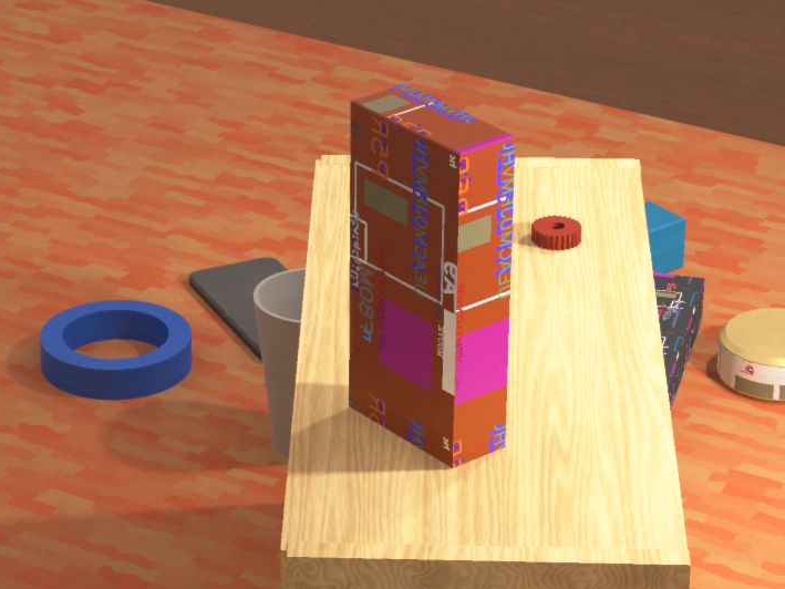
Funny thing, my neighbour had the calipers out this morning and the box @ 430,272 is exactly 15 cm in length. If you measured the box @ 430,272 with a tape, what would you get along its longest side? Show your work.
Physical span ≈ 15.0 cm (given)
There's nothing to calculate: the length is 15.0 cm.
